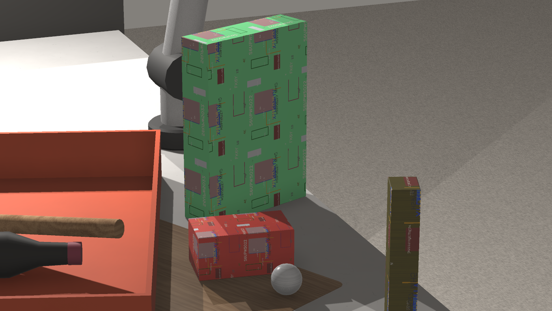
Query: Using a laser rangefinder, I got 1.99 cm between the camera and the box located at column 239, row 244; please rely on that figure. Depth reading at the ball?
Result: 1.93 meters
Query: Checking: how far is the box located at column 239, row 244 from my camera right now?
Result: Roughly 1.99 meters. The 1.99 cm figure must have the wrong number or unit.
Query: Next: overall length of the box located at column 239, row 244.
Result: 0.14 meters
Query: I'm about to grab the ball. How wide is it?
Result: 0.04 meters
